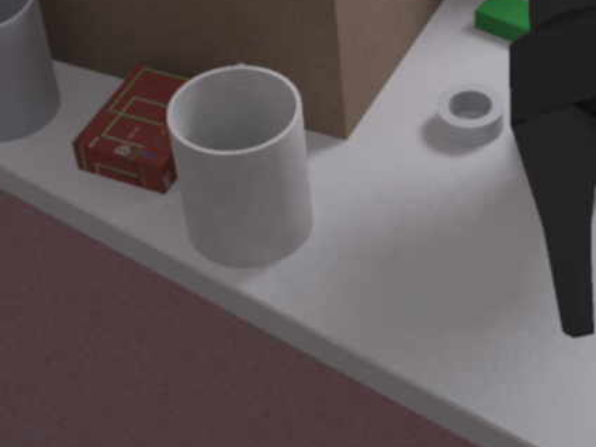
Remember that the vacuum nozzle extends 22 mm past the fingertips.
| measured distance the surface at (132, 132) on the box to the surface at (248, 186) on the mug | 151 mm |
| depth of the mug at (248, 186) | 1041 mm |
